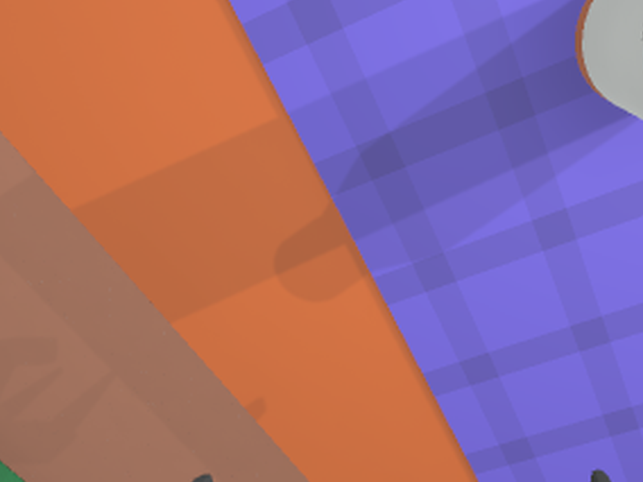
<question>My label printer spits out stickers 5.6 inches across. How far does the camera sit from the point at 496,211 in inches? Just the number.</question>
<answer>8.2</answer>
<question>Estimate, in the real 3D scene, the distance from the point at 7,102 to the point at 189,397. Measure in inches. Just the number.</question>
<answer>46.1</answer>
